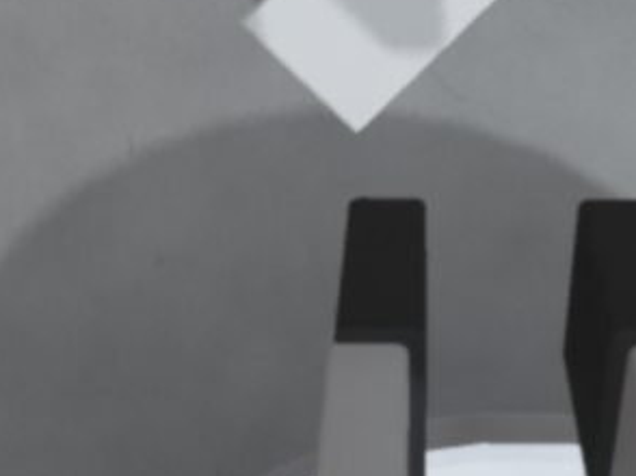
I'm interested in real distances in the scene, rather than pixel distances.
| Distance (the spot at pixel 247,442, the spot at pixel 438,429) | 6 centimeters |
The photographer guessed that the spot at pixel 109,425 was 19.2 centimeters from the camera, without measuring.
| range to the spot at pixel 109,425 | 20.7 centimeters |
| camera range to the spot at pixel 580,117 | 17.4 centimeters |
